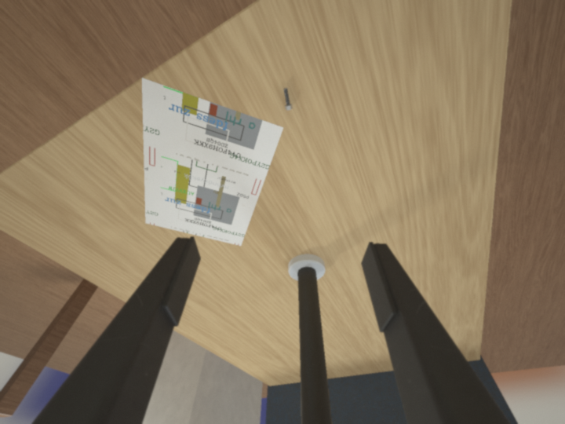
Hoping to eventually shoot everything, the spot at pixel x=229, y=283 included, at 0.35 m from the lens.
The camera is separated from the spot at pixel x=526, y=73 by 0.989 m.
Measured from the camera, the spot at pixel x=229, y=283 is 0.67 m away.
